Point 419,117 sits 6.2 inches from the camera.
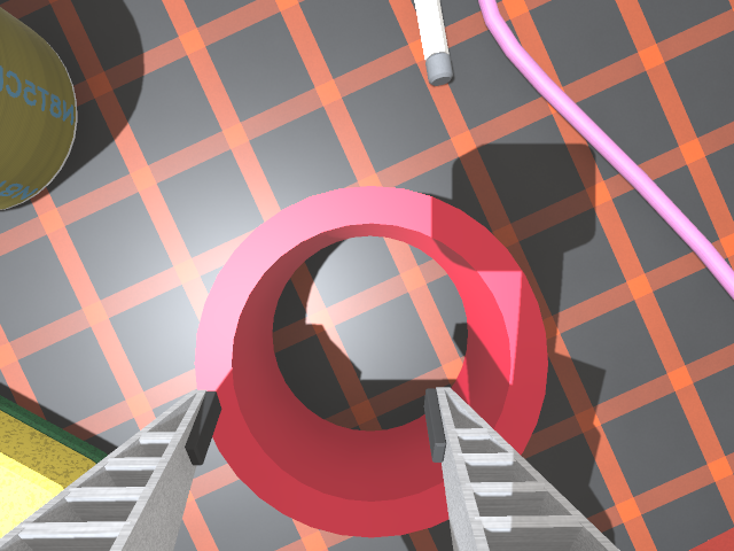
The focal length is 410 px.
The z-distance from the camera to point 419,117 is 6.2 inches.
